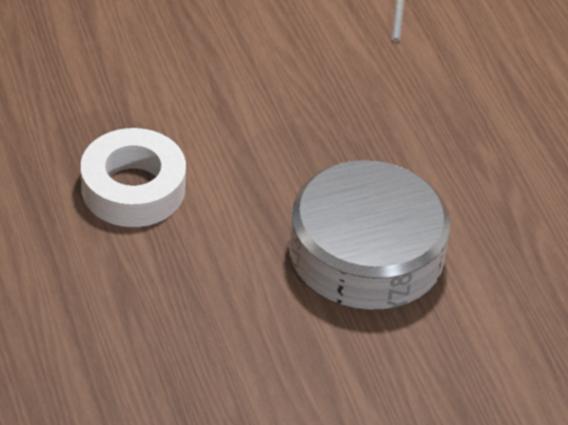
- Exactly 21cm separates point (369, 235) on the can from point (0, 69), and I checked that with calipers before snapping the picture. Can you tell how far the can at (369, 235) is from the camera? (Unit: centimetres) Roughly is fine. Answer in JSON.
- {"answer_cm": 74}
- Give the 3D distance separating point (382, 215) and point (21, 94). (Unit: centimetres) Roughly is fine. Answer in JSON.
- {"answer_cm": 19}
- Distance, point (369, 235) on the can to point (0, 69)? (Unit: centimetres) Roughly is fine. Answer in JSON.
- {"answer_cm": 21}
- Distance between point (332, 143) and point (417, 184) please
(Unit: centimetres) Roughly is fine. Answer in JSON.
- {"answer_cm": 7}
